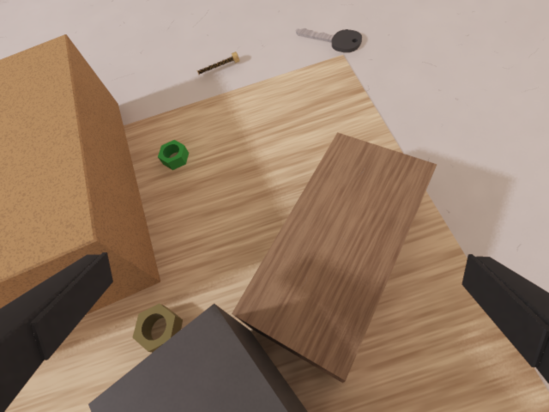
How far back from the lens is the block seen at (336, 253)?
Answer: ~14 cm
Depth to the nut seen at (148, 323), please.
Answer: ~17 cm
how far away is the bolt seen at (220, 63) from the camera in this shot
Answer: ~26 cm
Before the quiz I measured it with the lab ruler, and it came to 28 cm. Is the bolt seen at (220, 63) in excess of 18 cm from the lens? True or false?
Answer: True
